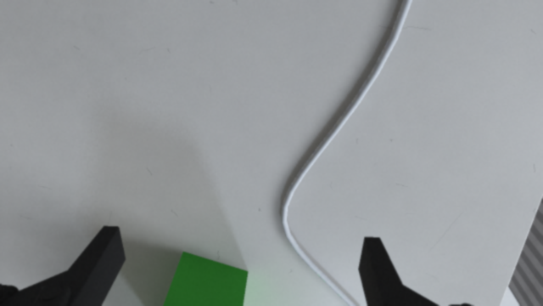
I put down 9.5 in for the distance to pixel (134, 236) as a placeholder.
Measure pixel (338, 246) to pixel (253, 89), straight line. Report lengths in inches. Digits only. 4.5
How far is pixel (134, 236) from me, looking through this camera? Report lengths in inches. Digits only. 9.4
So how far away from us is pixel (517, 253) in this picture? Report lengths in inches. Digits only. 8.9
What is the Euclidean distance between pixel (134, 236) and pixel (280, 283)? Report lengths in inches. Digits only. 4
